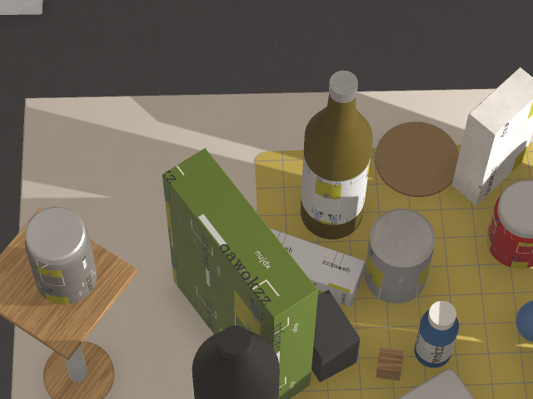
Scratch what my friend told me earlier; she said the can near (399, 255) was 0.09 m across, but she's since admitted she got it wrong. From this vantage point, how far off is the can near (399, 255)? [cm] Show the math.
True size: about 7.3 cm
Edges: (367, 251), (430, 260)
Apparent size = sqrt((430 - 367)^2 + (260 - 251)^2) = 64 px
Focal length: about 1620 px
Depth = focal length * true size / apparent size = 1620 * 7.3 / 64 = 184.8 cm
